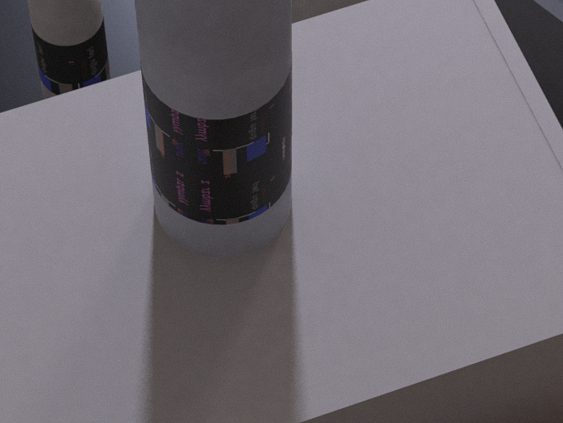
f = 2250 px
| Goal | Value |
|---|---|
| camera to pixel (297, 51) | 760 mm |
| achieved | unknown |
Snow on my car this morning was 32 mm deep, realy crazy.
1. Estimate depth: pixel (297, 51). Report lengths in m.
1.5 m
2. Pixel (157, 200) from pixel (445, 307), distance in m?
0.19 m
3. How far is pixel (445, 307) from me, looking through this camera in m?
1.39 m
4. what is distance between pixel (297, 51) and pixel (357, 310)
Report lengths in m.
0.2 m
